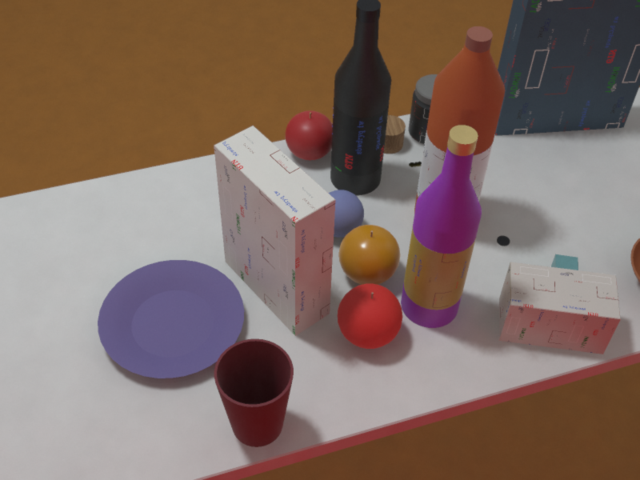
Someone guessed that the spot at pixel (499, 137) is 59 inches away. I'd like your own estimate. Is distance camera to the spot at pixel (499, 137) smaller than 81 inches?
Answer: yes
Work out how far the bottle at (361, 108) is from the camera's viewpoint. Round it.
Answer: about 44 inches
